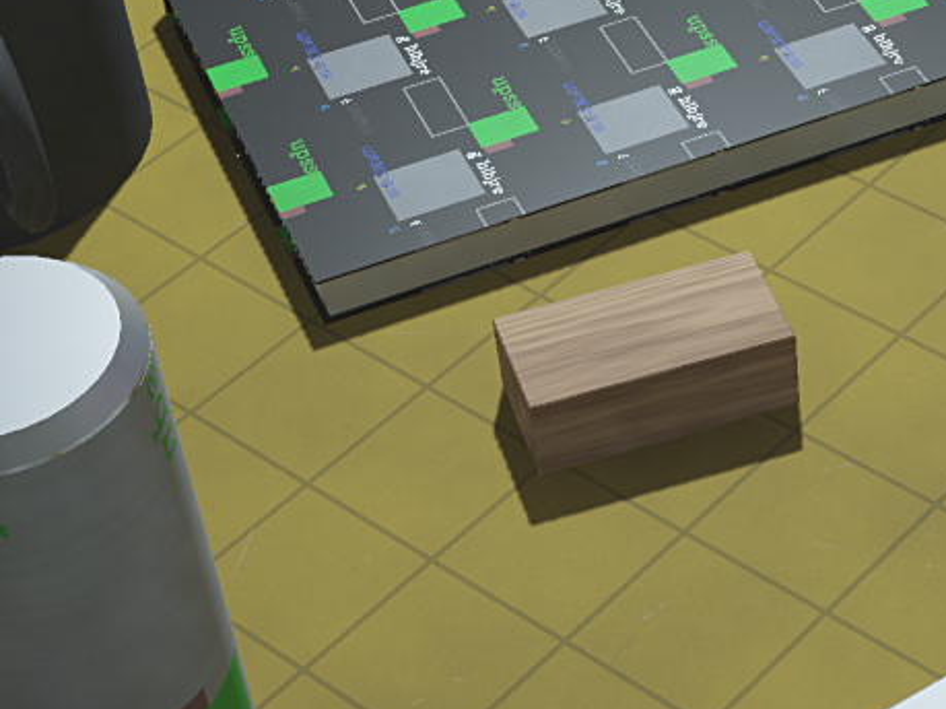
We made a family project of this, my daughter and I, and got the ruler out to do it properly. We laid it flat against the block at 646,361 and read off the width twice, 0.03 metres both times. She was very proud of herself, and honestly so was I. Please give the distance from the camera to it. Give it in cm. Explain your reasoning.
True size = 3.0 cm (from the question)
Edges: (627, 283), (670, 438)
Size in the image = sqrt((670 - 627)^2 + (438 - 283)^2) = 161 px
Focal length: about 2750 px
Depth = focal length * true size / size in the image = 2750 * 3.0 / 161 = 51.2 cm
